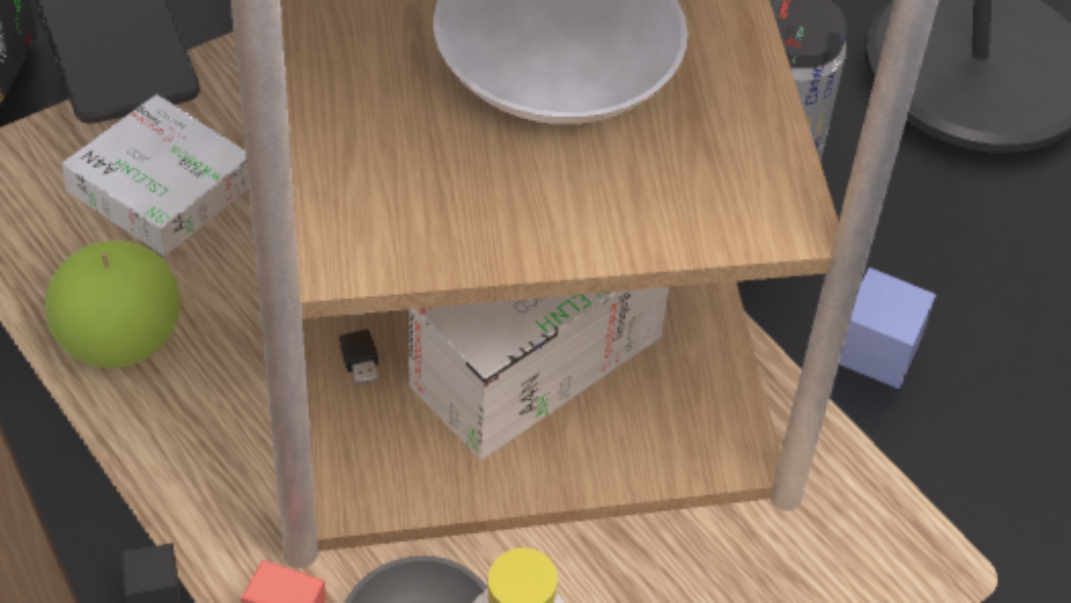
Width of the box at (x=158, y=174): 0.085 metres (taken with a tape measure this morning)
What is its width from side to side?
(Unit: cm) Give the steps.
Actual size = 8.5 cm, as given
No estimate is needed, so the answer is 8.5 cm.
